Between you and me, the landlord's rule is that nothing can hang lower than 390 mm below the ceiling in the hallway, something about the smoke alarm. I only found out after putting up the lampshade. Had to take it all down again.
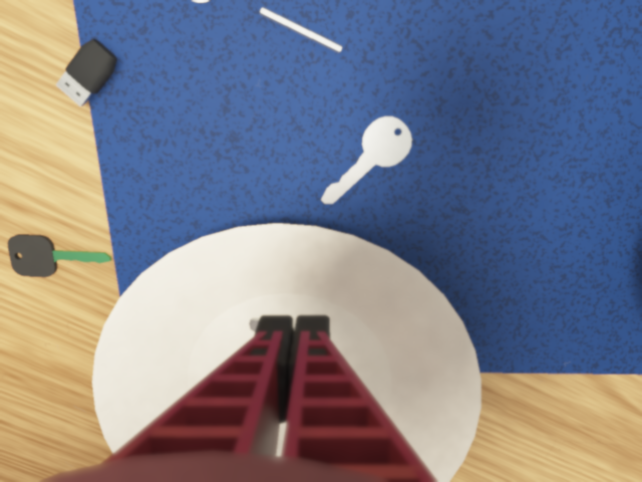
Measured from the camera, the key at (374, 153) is 217 mm away.
